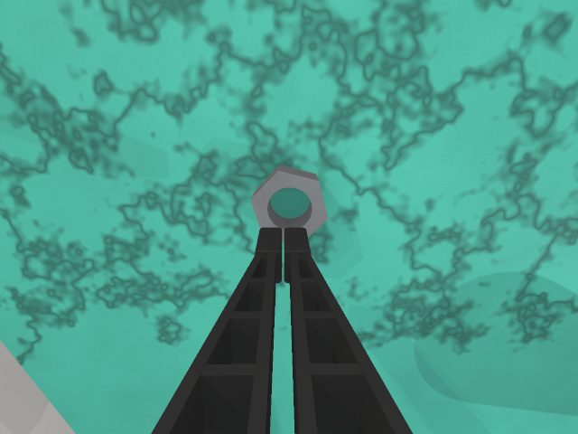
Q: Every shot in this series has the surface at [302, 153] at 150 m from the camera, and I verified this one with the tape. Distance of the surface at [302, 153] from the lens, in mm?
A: 150 m can't be right. It looks like about 150 mm.
